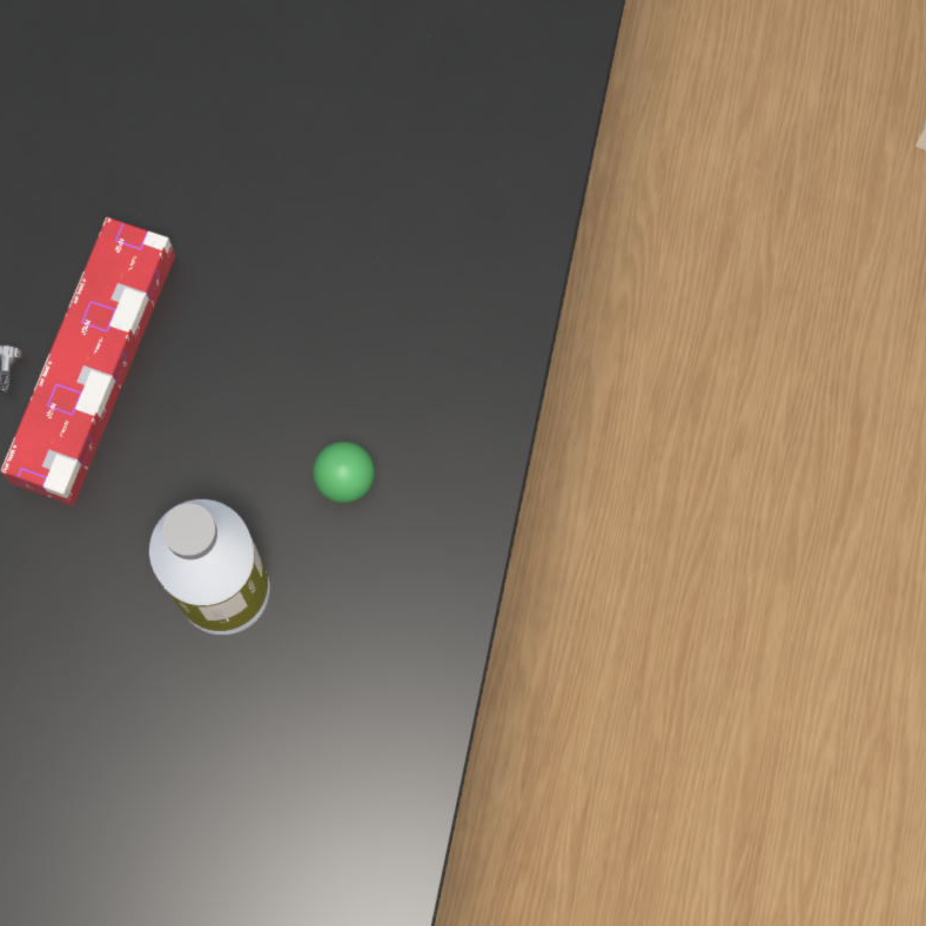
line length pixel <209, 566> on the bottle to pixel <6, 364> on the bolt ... 10.5 inches
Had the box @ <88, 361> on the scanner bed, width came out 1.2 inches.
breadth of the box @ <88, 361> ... 1.2 inches
